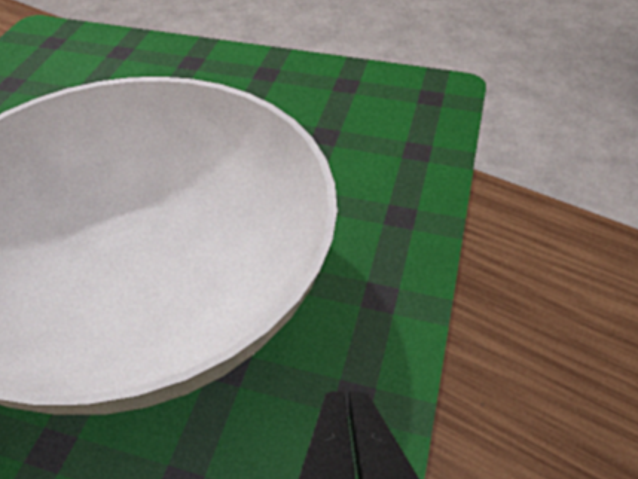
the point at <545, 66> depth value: 1748 millimeters
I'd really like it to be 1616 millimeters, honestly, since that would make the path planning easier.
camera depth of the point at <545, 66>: 1748 millimeters
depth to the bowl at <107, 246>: 292 millimeters
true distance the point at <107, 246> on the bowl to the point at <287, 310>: 125 millimeters
